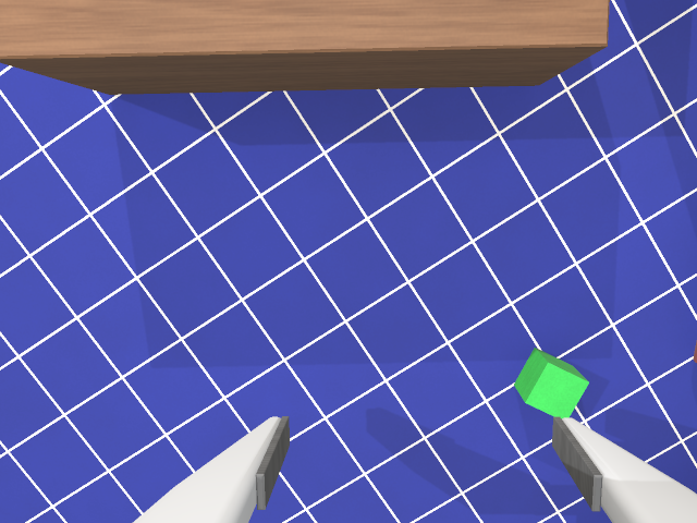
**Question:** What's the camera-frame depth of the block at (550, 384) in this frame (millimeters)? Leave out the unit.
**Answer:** 189

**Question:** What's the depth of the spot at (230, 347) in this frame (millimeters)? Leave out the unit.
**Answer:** 212

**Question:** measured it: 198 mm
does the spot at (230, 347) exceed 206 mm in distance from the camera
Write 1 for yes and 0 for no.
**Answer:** 0

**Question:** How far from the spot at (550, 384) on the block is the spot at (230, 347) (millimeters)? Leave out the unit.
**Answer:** 113

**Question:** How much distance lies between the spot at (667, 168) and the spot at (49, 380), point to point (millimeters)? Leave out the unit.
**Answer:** 233

